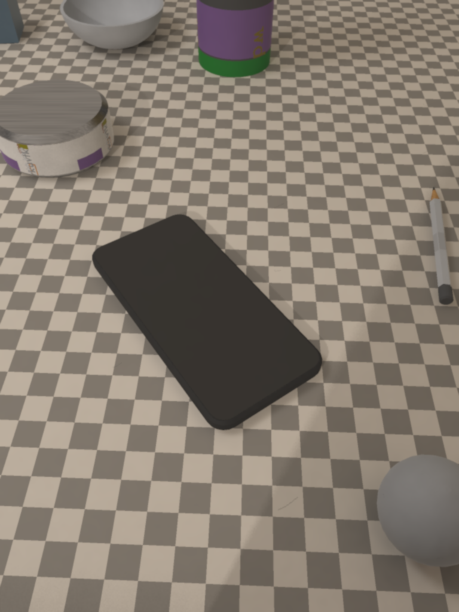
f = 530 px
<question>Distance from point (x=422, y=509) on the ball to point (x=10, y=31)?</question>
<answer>approximately 22 inches</answer>
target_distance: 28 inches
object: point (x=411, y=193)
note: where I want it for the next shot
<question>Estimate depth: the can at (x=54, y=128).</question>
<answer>approximately 14 inches</answer>
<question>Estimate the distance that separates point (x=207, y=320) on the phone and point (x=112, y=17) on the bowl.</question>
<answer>approximately 16 inches</answer>
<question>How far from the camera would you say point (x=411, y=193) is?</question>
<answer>approximately 15 inches</answer>
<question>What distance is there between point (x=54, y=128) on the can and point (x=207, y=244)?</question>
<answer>approximately 6 inches</answer>
